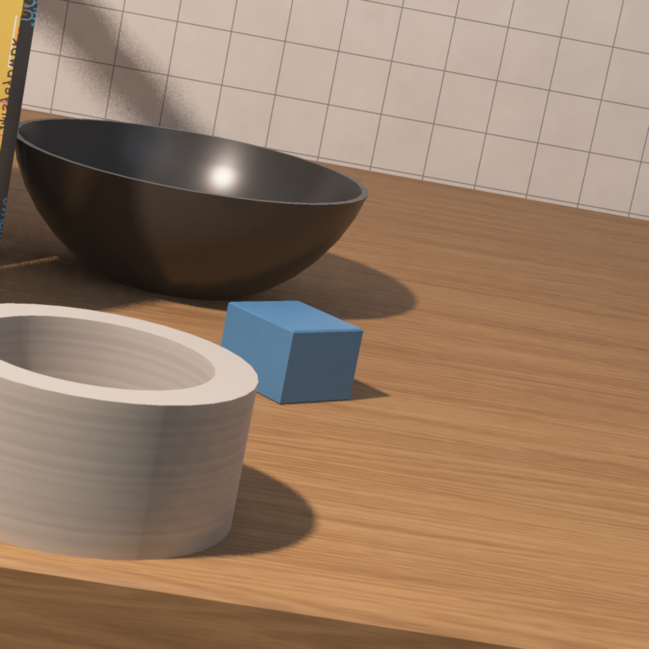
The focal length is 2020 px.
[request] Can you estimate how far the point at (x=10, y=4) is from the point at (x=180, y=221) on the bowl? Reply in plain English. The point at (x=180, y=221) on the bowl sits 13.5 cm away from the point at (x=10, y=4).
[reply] 13.5 cm, going by the figure you gave.
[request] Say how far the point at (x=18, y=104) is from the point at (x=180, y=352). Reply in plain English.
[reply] 26.4 cm
